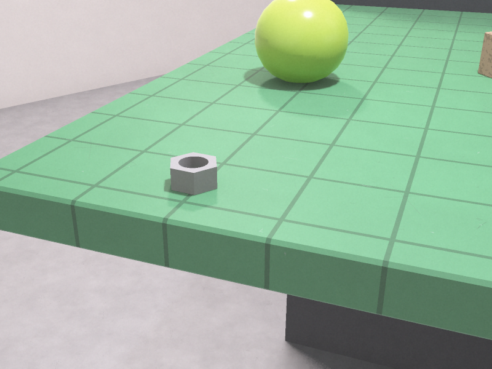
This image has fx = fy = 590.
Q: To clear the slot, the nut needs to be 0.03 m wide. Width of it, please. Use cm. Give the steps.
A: Distance ≈ 32.5 cm
Endpoints: (170, 173), (216, 173)
Apparent size = 216 − 170 = 46 px
Actual size = distance × apparent size ÷ focal length = 32.5 × 46 ÷ 590 = 2.5 cm
